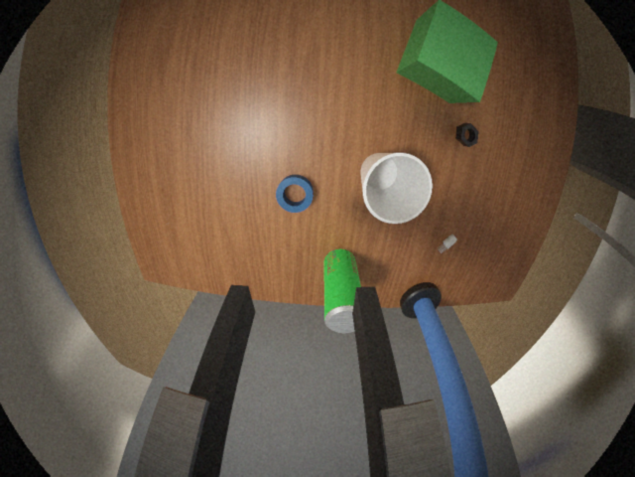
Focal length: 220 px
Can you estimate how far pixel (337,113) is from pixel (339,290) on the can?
0.231 m

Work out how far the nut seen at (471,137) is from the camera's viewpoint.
0.256 m

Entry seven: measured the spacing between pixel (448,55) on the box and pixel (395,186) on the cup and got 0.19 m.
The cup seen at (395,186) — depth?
0.291 m

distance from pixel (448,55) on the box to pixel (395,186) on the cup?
0.19 m

